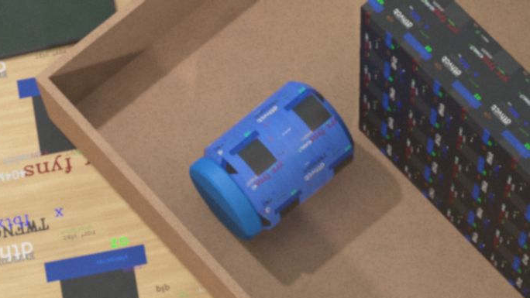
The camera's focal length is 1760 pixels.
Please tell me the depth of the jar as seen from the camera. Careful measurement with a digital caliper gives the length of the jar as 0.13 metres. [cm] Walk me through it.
Actual size = 13.0 cm, as given
Edges: (211, 210), (334, 109)
Apparent size = sqrt((334 - 211)^2 + (210 - 109)^2) = 159 px
Depth = focal length * actual size / apparent size = 1760 * 13.0 / 159 = 143.9 cm
